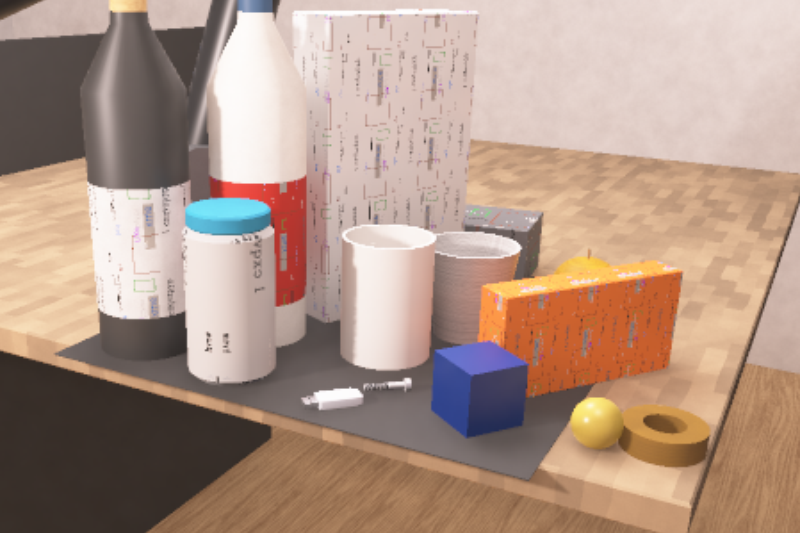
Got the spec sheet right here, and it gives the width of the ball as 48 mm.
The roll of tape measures 78 mm across.
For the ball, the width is 48 mm.
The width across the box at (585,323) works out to 129 mm.
